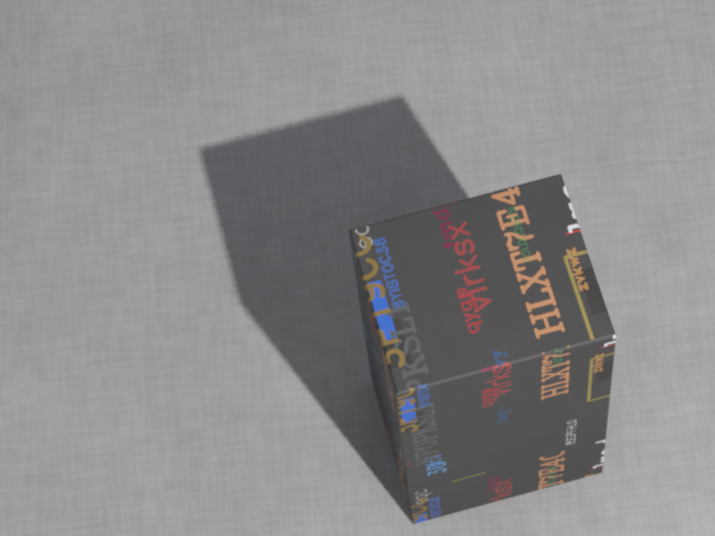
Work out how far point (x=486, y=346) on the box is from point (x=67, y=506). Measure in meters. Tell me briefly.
~0.222 metres
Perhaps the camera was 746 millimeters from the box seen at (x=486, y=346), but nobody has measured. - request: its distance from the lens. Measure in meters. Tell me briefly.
Close to 0.793 metres.
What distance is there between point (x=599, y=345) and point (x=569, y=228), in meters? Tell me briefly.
Straight line: 0.043 metres.
